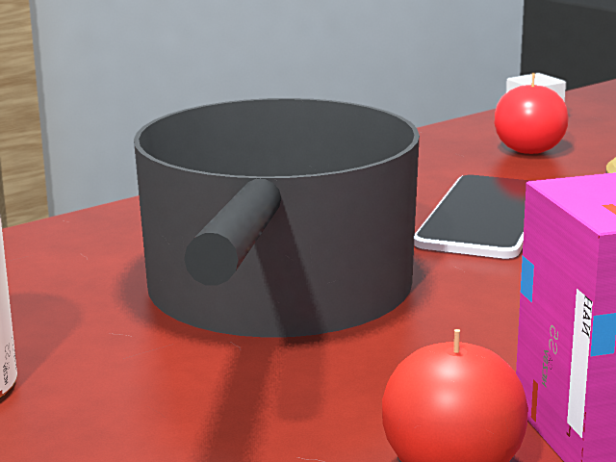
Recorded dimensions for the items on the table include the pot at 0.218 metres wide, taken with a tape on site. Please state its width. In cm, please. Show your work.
Physical span = 21.8 cm (your figure)
Answer: 21.8 cm
